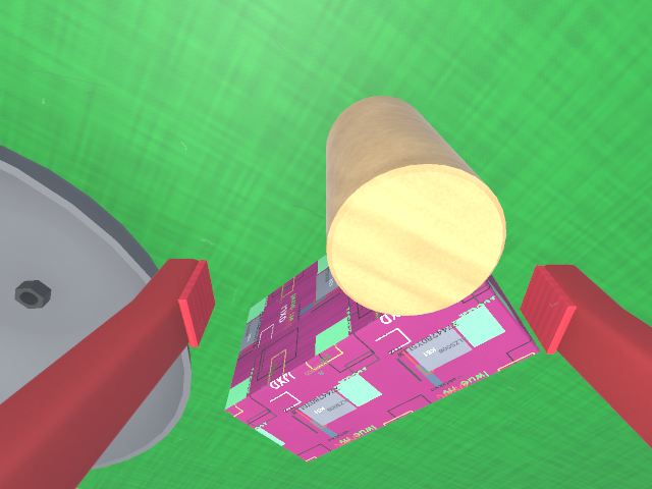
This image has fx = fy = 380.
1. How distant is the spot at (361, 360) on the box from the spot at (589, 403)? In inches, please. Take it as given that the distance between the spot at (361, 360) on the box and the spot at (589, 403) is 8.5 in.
Straight line: 8.5 in.
